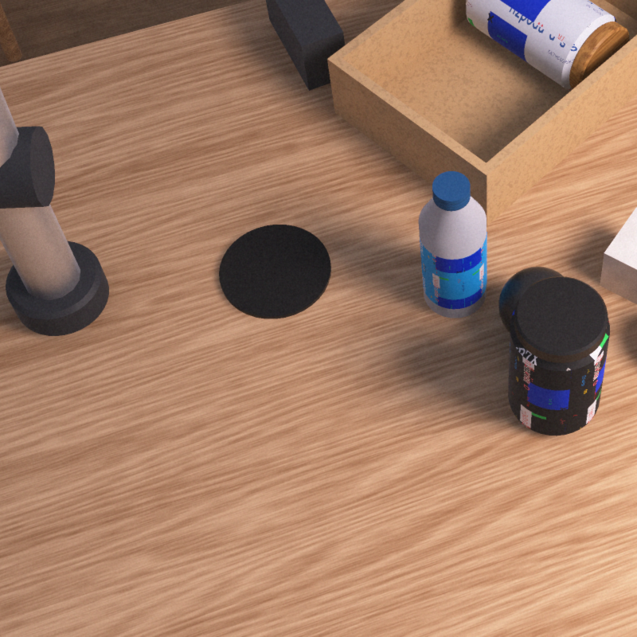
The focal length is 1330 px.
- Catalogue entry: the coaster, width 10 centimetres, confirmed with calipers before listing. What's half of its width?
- 5 centimetres.
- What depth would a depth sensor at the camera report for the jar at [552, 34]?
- 126 centimetres.
